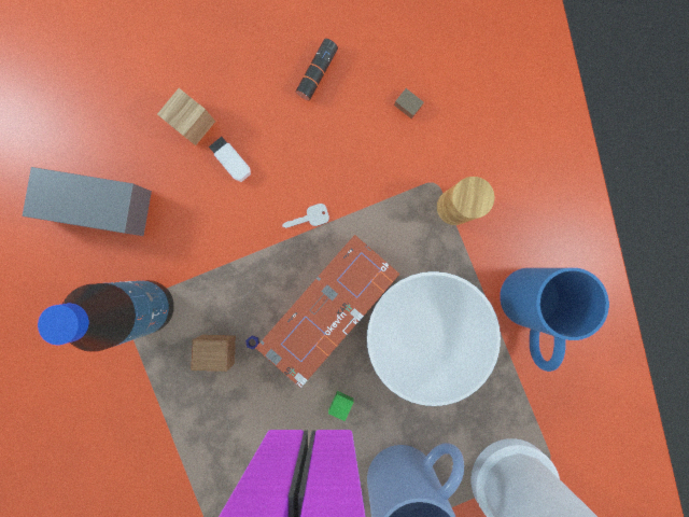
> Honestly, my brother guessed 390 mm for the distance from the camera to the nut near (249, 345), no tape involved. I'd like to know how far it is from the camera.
roughly 450 mm
